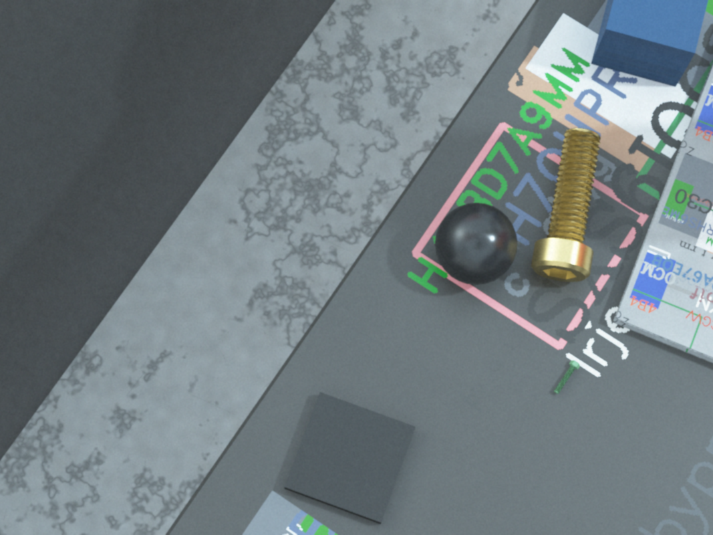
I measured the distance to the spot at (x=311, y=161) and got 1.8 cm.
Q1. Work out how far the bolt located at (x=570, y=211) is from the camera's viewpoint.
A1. 0.903m

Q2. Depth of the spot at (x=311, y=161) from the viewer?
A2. About 1.755m, going by the photo. Is 1.8 cm a typo?

